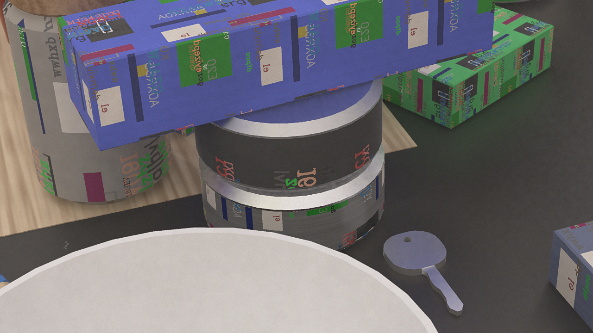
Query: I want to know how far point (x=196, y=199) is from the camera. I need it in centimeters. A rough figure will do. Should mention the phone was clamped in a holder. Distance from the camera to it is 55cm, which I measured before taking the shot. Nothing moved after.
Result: 55cm
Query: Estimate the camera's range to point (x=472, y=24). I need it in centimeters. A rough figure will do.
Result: About 50cm
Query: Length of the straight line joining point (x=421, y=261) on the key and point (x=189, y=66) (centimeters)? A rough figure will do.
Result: About 13cm
